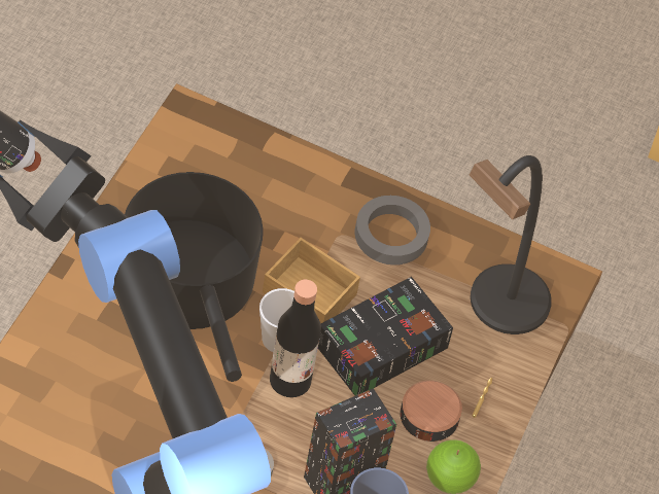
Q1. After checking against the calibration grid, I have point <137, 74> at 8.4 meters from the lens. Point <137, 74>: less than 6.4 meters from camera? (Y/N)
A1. N

